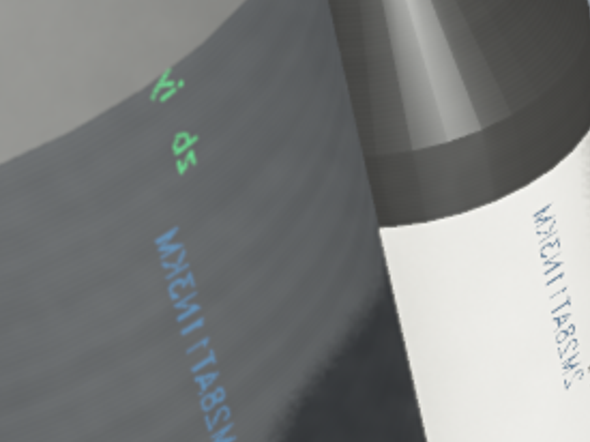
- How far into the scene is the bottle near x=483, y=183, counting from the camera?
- 36 centimetres
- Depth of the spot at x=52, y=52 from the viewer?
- 22.9 centimetres
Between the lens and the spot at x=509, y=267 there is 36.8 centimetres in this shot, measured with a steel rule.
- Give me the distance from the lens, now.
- 36.8 centimetres
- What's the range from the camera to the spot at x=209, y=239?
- 24.8 centimetres
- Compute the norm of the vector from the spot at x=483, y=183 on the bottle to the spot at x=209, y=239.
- 11.6 centimetres
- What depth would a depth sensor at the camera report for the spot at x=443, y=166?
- 35.7 centimetres
